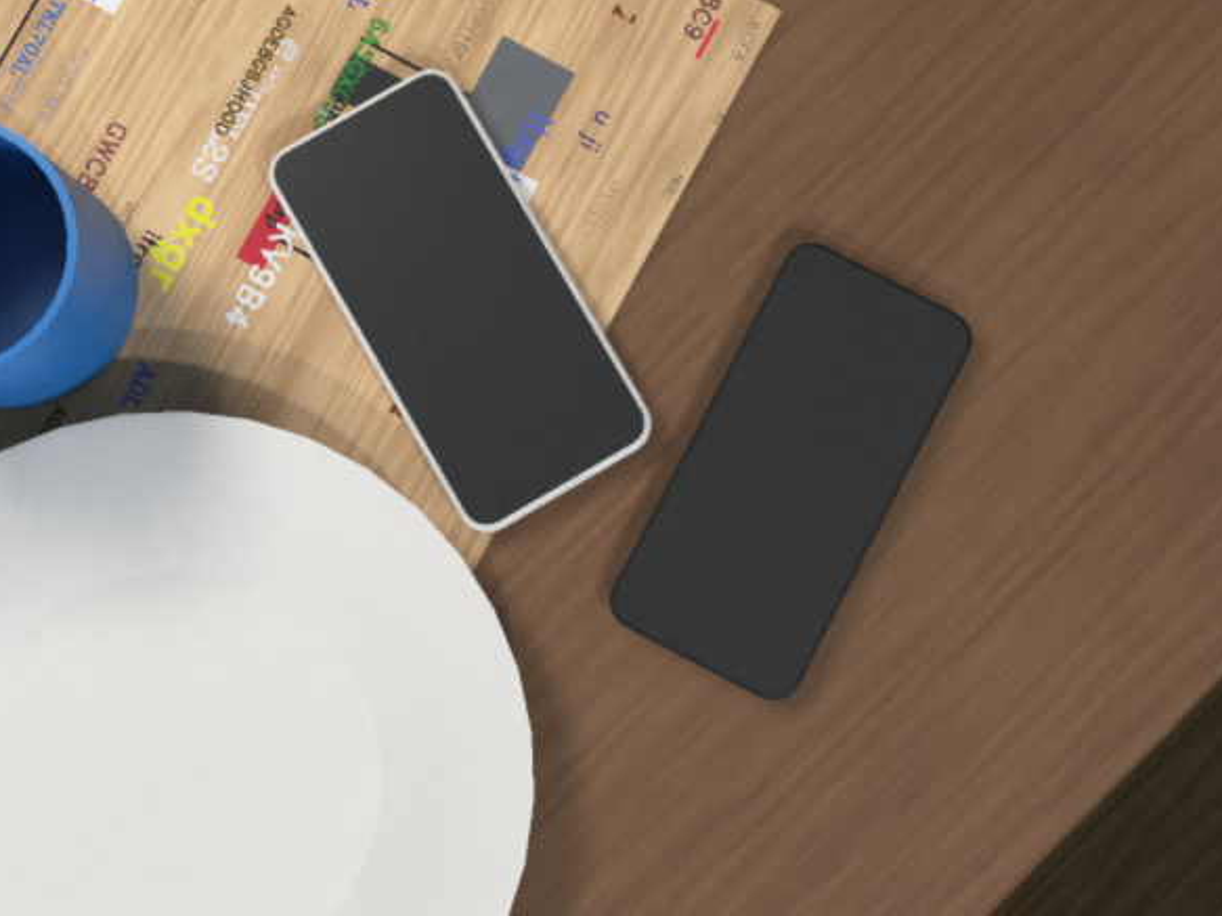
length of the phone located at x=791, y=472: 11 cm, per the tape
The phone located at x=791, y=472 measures 5.3 cm across.
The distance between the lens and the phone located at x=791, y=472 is 75.1 cm.
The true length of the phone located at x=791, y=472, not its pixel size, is 11 cm.
